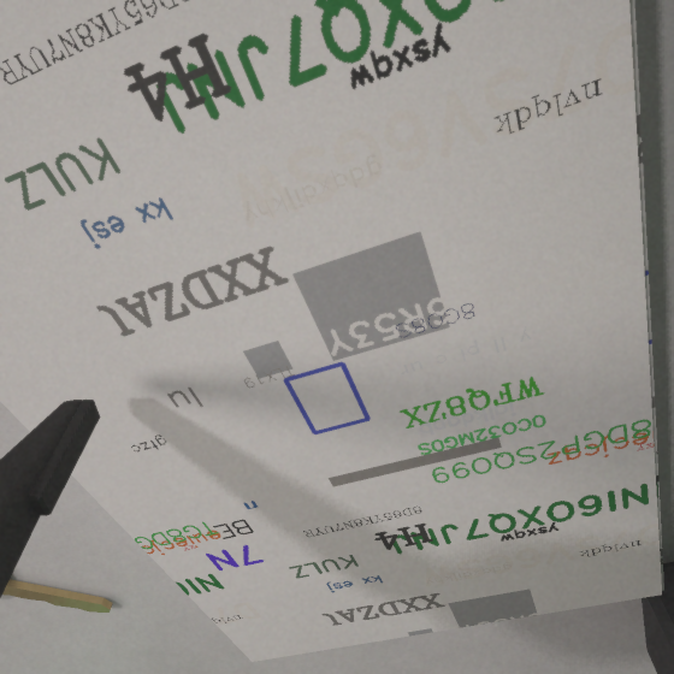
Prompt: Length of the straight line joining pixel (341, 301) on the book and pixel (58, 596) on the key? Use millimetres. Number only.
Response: 144

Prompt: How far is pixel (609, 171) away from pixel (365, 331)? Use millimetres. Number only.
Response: 45

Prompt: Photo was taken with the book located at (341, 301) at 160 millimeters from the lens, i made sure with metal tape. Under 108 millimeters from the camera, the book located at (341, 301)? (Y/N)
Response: N

